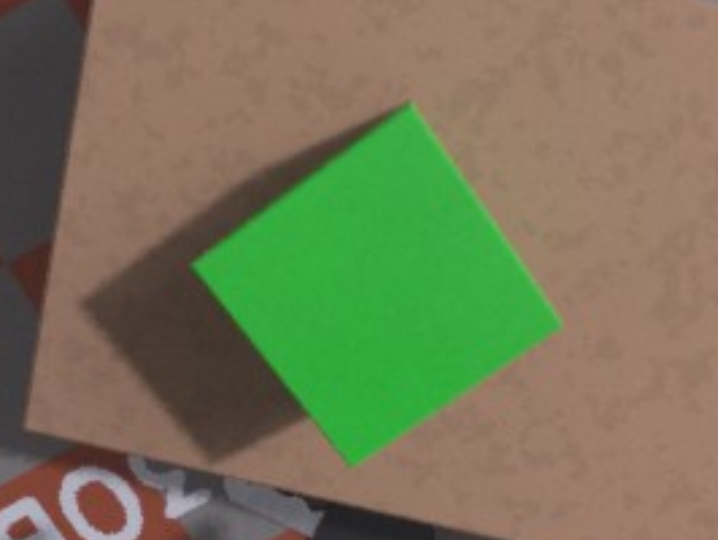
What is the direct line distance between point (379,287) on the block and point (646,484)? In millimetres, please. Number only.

65

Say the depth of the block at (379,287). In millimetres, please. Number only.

111

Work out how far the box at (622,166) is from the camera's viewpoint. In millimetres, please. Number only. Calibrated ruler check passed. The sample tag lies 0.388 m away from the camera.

138

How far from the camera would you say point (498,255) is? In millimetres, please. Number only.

109

